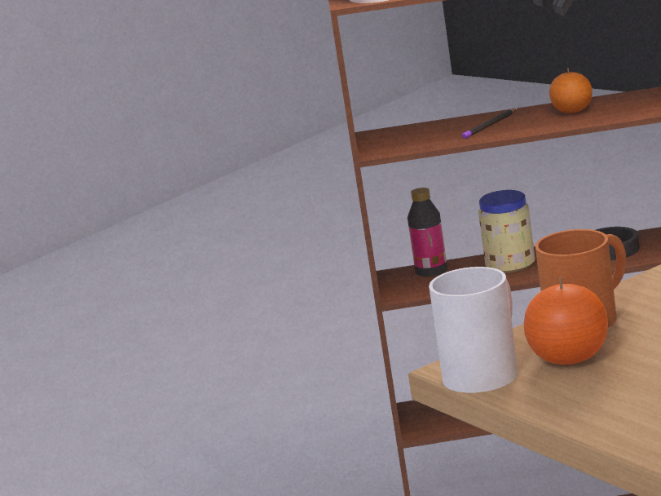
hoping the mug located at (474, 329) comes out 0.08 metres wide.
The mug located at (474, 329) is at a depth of 1.88 metres.
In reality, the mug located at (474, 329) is 0.07 metres wide.
